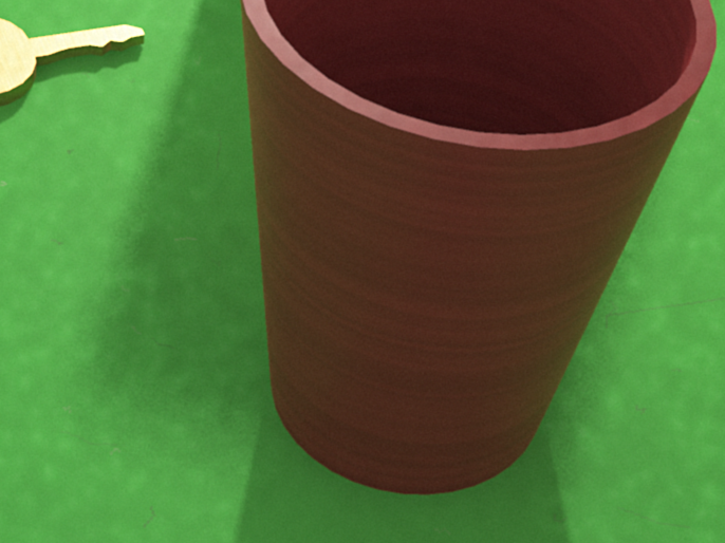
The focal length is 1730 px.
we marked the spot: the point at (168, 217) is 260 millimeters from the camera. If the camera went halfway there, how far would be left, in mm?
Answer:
130 millimeters
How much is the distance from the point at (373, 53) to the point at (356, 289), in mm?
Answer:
roughly 41 millimeters
